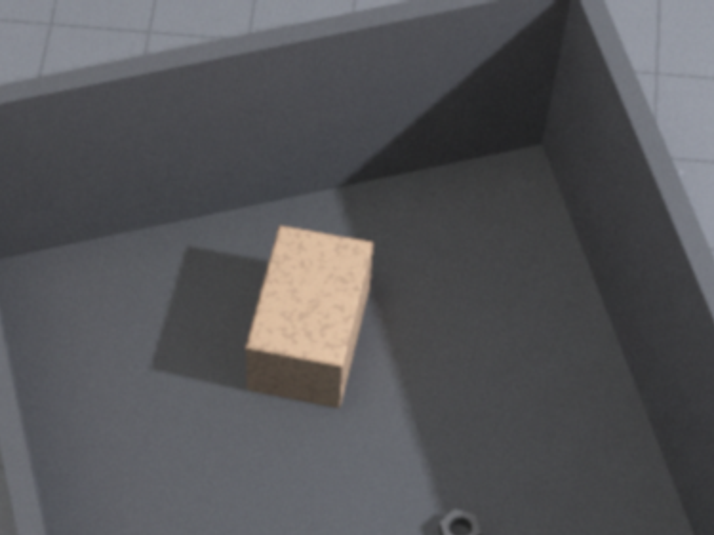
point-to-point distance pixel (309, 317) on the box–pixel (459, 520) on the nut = 11.4 cm
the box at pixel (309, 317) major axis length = 7.7 cm
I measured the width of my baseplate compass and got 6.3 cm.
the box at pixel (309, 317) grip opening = 4.6 cm
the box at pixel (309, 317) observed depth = 87.5 cm
